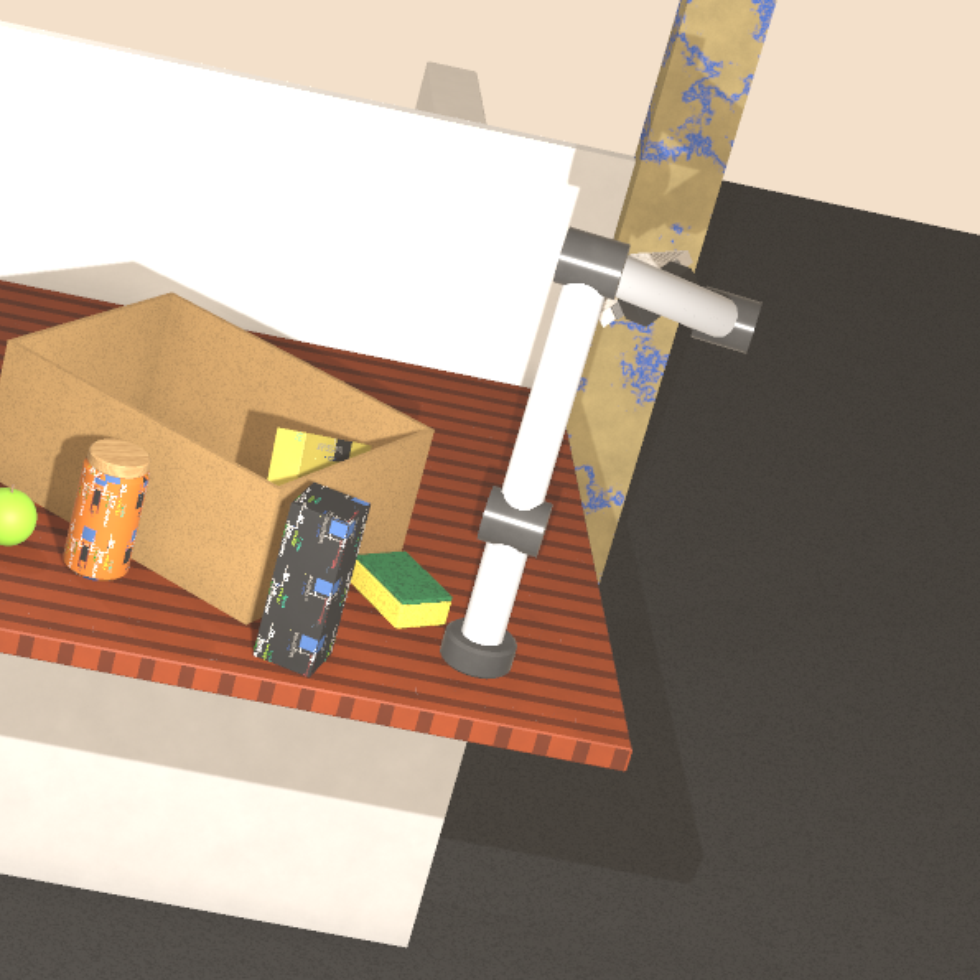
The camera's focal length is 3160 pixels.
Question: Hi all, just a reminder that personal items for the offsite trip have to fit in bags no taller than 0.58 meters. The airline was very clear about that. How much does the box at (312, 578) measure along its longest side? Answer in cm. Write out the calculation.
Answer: Distance ≈ 339.7 cm
Opposite edges: (287, 668), (334, 491)
Apparent size = √((334 - 287)² + (668 - 491)²) = 183 px
Physical size = distance × apparent size / focal length = 339.7 × 183 / 3160 = 19.7 cm
